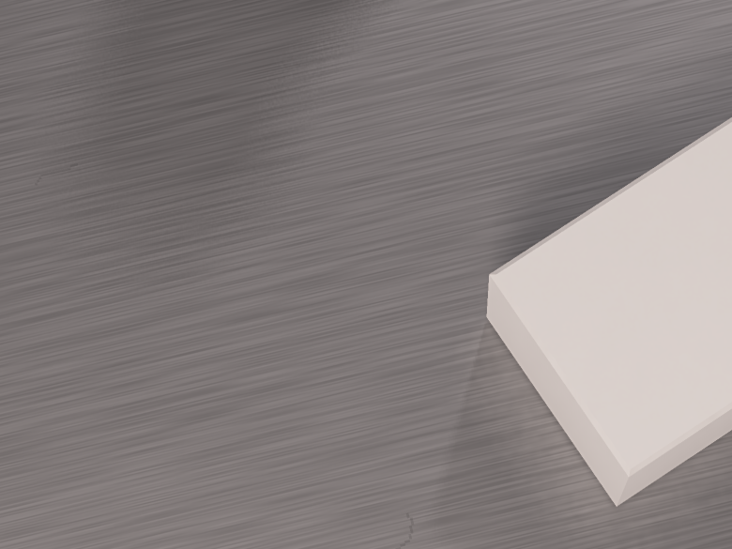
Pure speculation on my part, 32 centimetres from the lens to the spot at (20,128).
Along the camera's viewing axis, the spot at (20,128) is 44.7 centimetres out.
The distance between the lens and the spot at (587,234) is 40.7 centimetres.
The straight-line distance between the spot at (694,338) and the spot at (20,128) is 12.5 centimetres.
